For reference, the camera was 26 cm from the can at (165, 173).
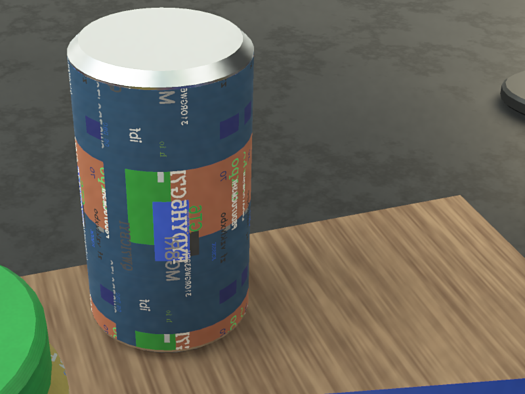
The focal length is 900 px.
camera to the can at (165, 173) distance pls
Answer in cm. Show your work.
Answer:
Distance = 26.0 cm, as given
There's nothing to calculate: the depth is 26.0 cm.
